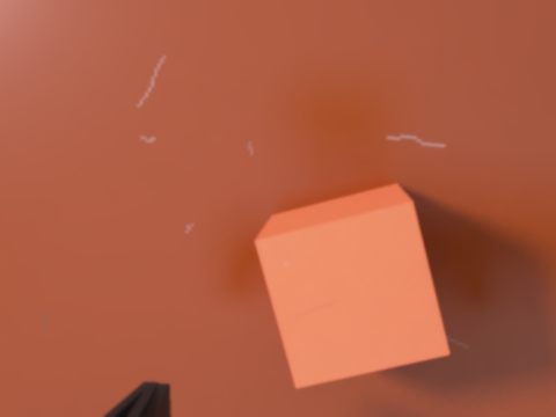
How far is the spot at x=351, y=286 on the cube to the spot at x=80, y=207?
About 7.9 cm

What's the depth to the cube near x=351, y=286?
About 12.4 cm

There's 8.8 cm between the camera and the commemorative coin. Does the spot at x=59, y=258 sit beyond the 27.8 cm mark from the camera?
Nope

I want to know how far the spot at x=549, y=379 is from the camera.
About 15.6 cm

